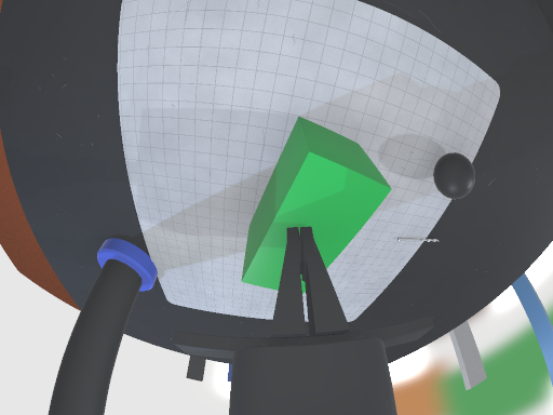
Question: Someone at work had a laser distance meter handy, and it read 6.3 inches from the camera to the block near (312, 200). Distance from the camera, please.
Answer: That's 6.3 inches.

